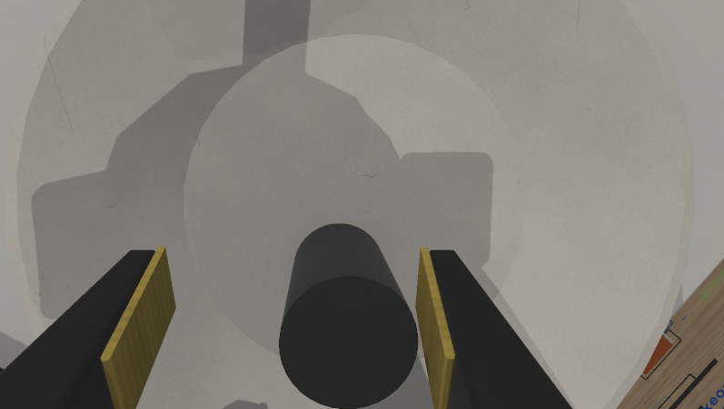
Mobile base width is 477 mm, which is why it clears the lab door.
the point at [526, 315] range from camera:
164 mm
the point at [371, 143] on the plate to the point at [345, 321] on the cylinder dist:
67 mm
